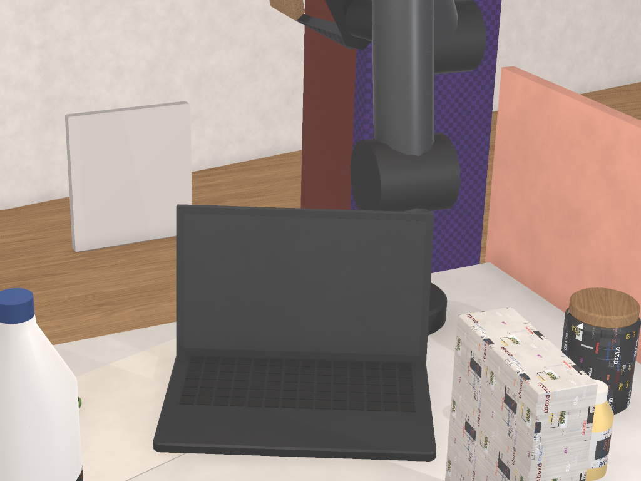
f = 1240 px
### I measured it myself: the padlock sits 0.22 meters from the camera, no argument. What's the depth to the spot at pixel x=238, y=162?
About 4.79 meters from the camera.

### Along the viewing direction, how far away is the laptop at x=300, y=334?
About 1.48 meters from the camera.

